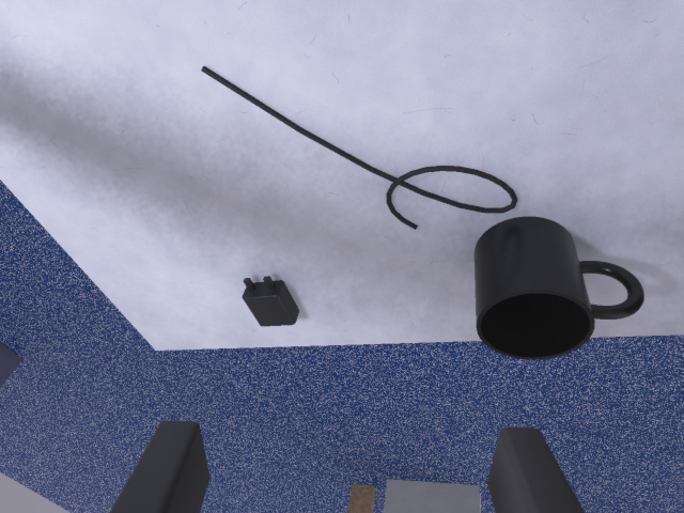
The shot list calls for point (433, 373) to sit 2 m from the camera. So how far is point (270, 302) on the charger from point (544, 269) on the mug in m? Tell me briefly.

That's roughly 0.249 m.

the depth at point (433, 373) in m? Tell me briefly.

1.883 m or so.

